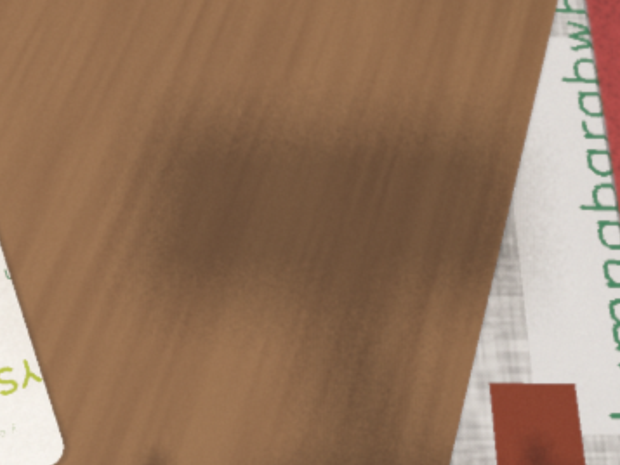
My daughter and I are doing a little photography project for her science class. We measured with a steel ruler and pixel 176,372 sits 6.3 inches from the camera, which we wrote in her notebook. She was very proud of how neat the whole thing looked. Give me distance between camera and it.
6.3 inches
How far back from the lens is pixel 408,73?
7.4 inches
